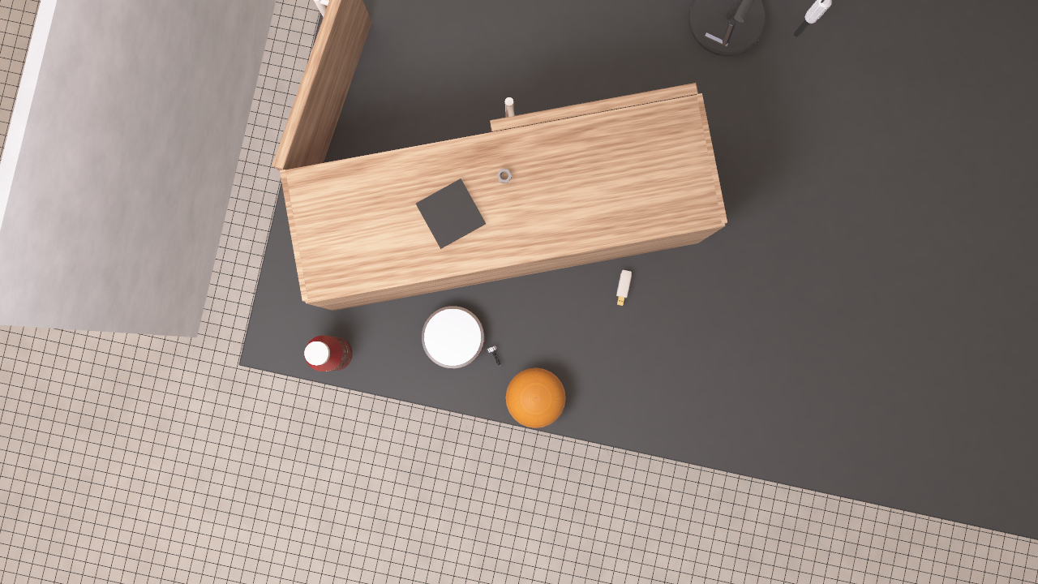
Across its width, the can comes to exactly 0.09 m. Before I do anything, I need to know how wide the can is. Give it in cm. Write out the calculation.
Real span ≈ 9.0 cm (as stated)
So the width is 9.0 cm.
